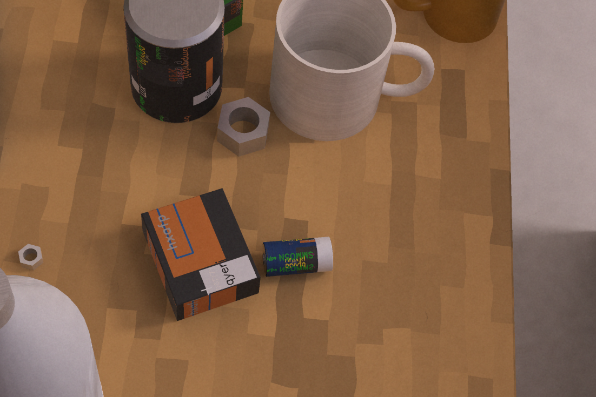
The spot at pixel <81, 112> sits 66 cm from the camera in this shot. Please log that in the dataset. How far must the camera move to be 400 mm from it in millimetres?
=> 260 mm.
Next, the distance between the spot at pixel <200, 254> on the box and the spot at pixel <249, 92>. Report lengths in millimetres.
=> ~122 mm.
